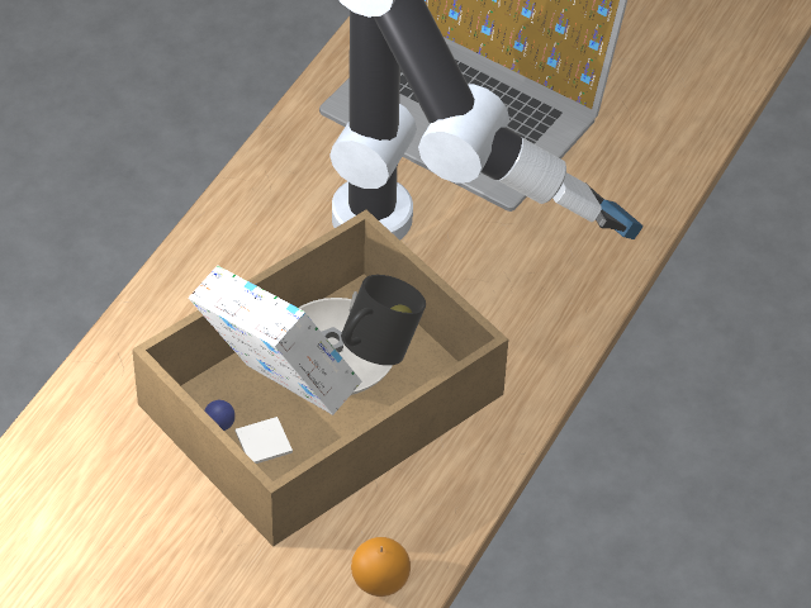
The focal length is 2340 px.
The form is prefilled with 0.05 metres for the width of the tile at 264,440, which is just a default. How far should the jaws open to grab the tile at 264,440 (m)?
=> approx. 0.06 metres
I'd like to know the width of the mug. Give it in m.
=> approx. 0.09 metres
